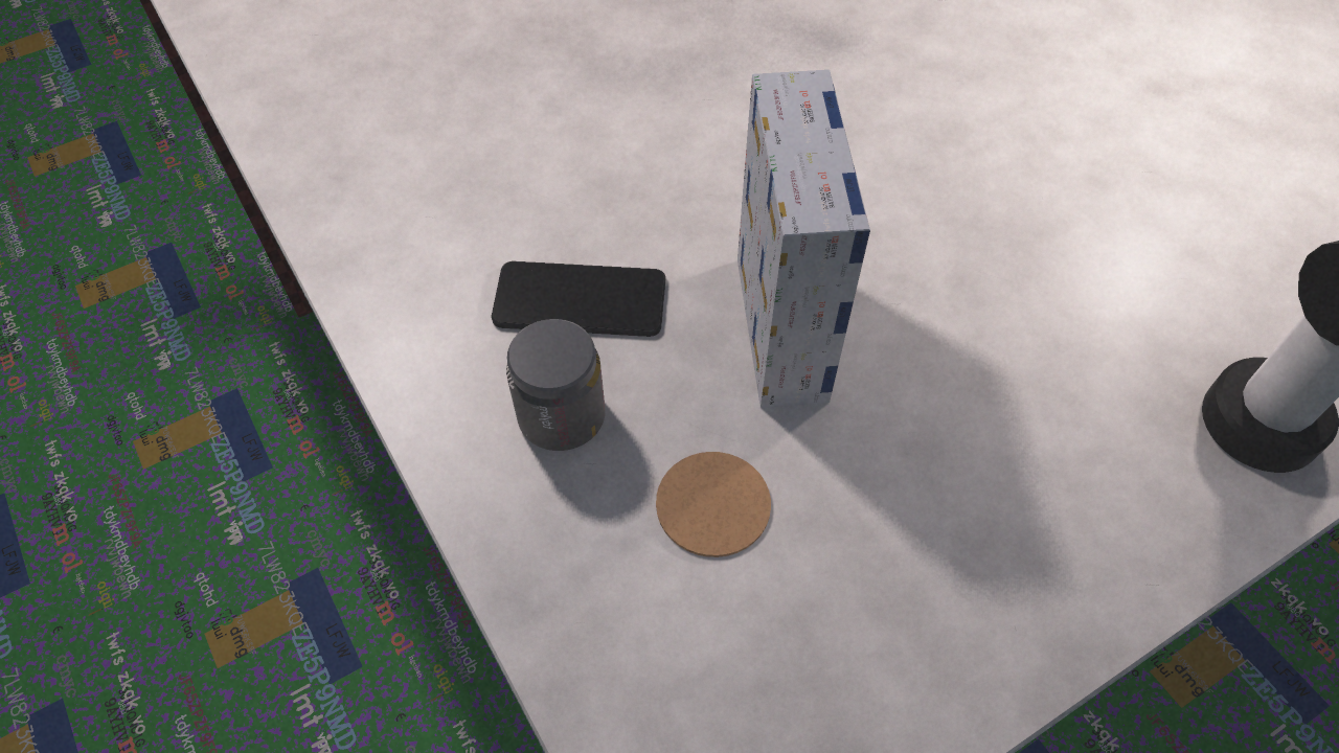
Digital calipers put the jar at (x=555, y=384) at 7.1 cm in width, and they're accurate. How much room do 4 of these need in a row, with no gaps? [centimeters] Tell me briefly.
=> That would be 28.4 cm.
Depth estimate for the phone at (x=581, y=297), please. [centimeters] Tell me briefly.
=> Along the camera's viewing axis, the phone at (x=581, y=297) is 95.1 cm out.
